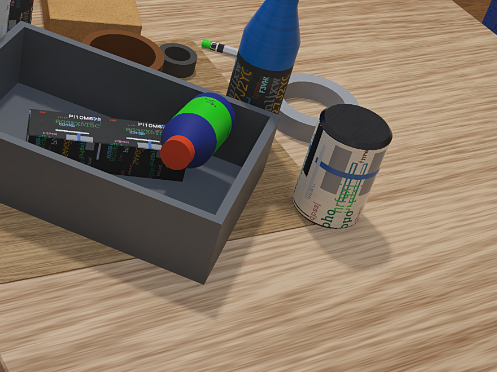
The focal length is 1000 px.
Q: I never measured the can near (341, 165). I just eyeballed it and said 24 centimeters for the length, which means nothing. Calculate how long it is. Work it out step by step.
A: Depth ~ 100.3 cm
Opposite edges: (320, 225), (363, 107)
Span in the image = sqrt((363 - 320)**2 + (225 - 107)**2) = 126 px
Physical span = depth * span in the image / focal length = 100.3 * 126 / 1000 = 12.6 cm
